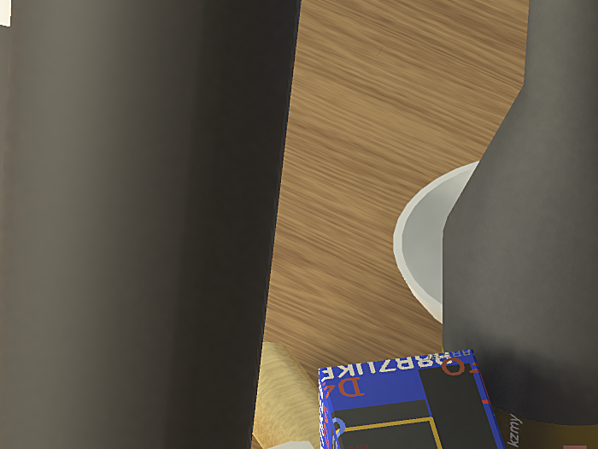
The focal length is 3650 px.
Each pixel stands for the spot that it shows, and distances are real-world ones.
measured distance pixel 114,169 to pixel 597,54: 25.3 centimetres.
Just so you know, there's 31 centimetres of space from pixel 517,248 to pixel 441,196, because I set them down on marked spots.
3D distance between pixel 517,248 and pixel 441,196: 31 centimetres.
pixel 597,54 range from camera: 95.9 centimetres.
